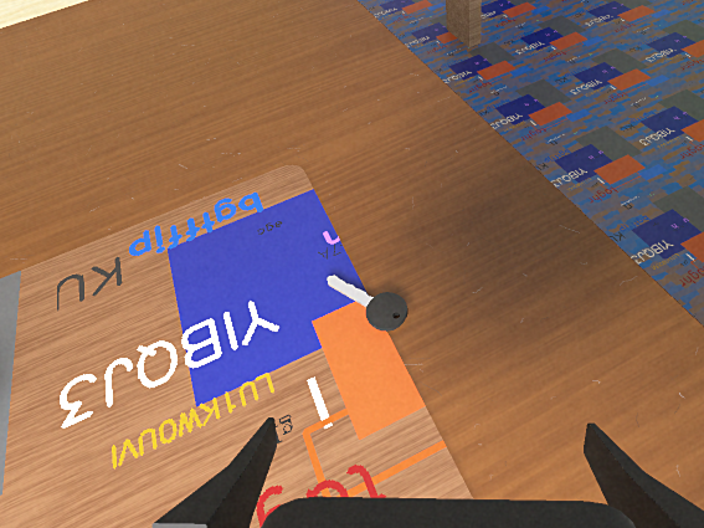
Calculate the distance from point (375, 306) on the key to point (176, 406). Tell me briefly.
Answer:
I get 117 millimetres.
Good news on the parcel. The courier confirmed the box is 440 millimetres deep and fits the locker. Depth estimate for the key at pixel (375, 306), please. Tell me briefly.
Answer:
The depth is 256 millimetres.
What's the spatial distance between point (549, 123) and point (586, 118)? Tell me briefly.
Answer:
Looks like 121 millimetres.
